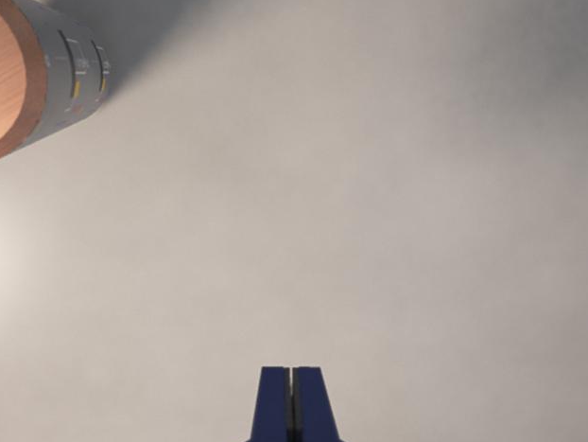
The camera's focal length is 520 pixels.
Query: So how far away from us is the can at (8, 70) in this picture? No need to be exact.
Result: 13 cm
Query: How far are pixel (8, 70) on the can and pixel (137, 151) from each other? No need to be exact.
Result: 14 cm
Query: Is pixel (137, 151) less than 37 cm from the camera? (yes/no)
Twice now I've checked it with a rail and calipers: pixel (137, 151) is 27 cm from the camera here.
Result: Yes
